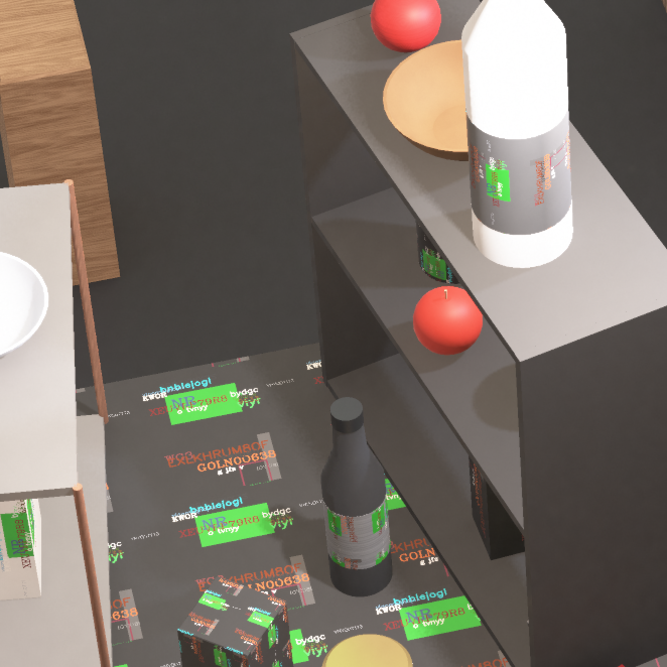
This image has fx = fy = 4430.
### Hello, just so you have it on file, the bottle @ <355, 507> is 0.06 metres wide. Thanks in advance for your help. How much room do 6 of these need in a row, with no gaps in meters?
That comes to 0.36 m.

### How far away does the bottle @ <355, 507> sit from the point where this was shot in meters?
The distance from the camera to the bottle @ <355, 507> is 4.19 m.

